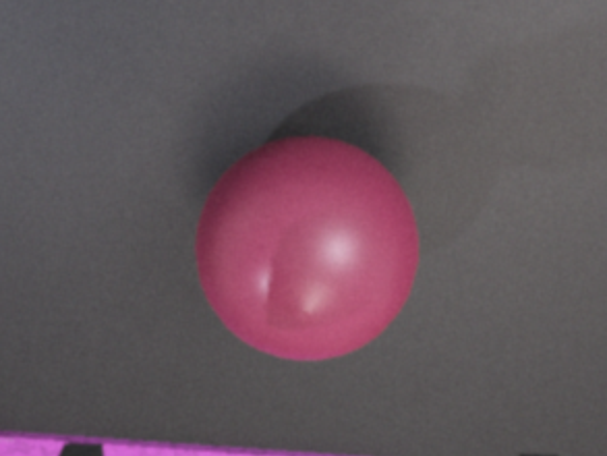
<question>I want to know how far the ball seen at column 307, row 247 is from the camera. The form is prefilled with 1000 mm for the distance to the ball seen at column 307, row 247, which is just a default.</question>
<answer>~183 mm</answer>
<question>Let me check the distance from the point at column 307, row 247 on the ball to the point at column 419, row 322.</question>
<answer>~87 mm</answer>
